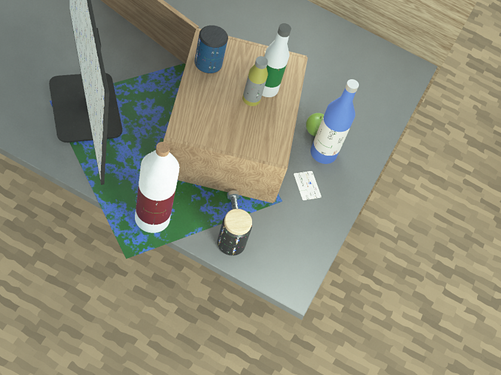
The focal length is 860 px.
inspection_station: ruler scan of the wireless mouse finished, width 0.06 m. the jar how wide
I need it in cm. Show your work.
Depth ≈ 206.9 cm
Opposite edges: (221, 227), (248, 236)
Apparent size = √((248 - 221)² + (236 - 227)²) = 28 px
True size = depth × apparent size / focal length = 206.9 × 28 / 860 = 6.7 cm
